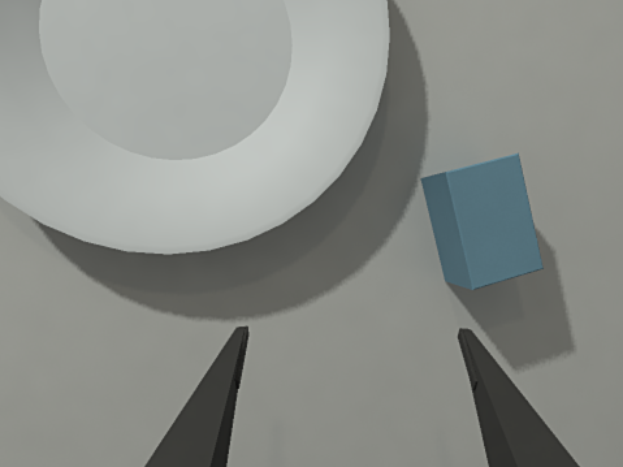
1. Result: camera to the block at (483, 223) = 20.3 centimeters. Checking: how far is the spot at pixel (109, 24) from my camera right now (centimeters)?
approximately 21.3 cm
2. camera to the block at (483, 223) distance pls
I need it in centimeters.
20.3 cm
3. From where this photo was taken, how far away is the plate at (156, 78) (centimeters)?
approximately 21.5 cm
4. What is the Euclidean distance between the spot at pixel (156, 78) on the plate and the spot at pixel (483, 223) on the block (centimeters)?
approximately 15 cm
